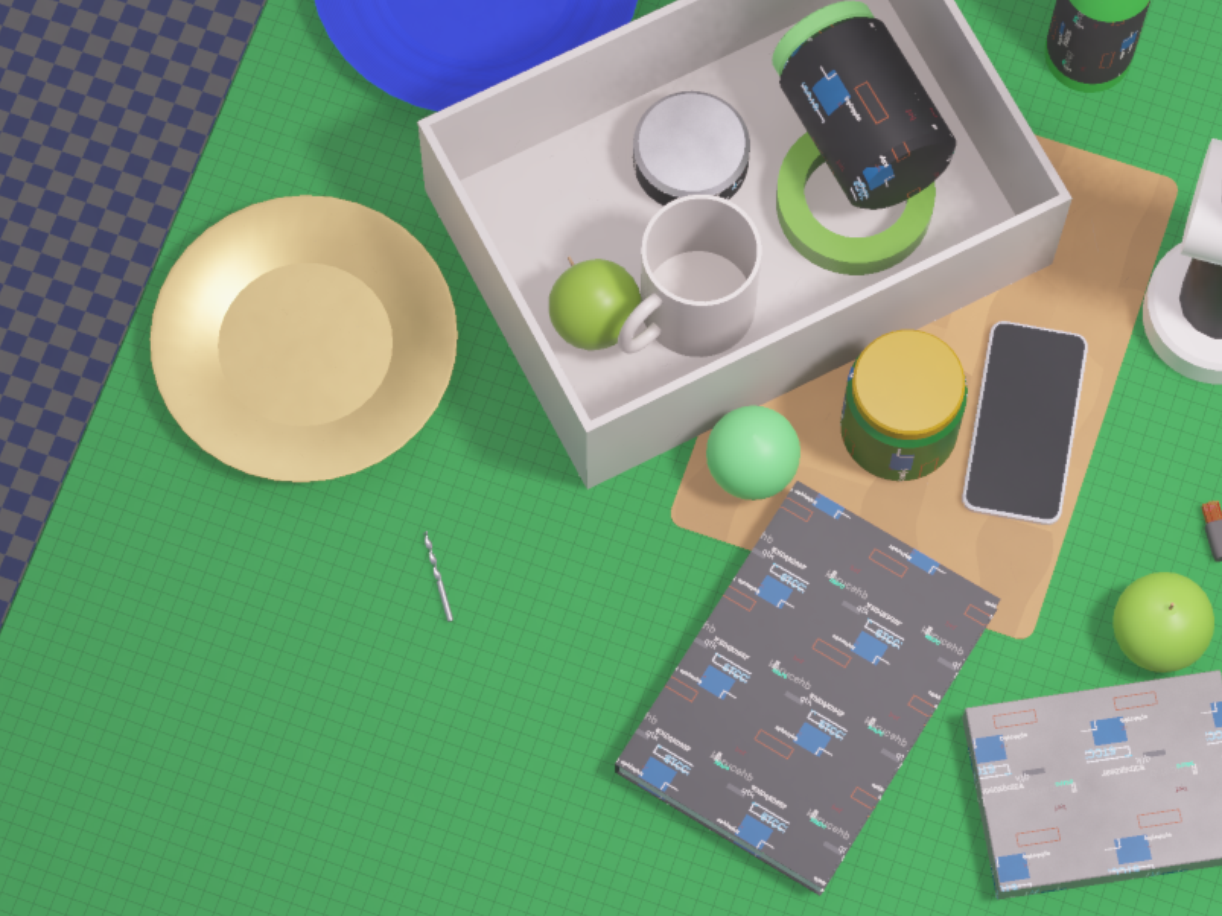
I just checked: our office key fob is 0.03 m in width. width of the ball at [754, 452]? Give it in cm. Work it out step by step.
Distance from the camera ≈ 263.7 cm
Opposite edges: (706, 453), (799, 453)
Span in the image = 799 - 706 = 93 px
Focal length ≈ 3770 px
Actual span = distance from the camera × span in the image / focal length = 263.7 × 93 / 3770 = 6.5 cm
